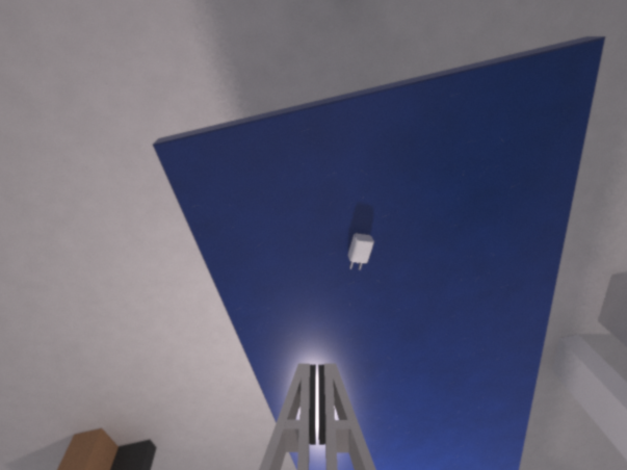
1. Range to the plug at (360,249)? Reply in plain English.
It's about 46.4 centimetres away.
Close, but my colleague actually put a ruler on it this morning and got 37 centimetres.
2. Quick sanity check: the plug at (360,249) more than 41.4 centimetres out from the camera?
No
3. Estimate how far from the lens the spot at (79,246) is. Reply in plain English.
Depth: 107.9 centimetres.
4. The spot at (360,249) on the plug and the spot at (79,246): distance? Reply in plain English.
It comes to 104.1 centimetres.
